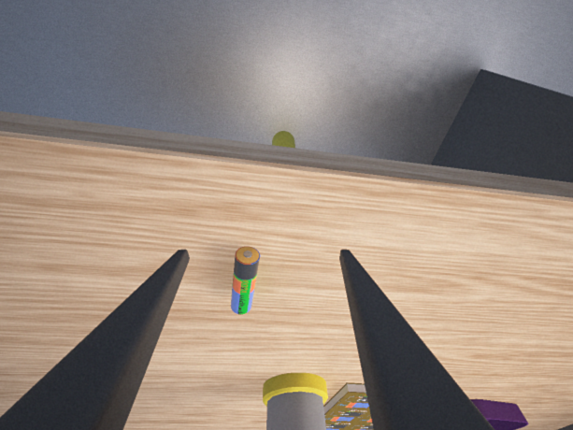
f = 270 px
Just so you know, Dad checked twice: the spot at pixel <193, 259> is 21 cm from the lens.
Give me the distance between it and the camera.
21 cm

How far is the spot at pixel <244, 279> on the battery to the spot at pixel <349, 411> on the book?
approx. 36.9 cm

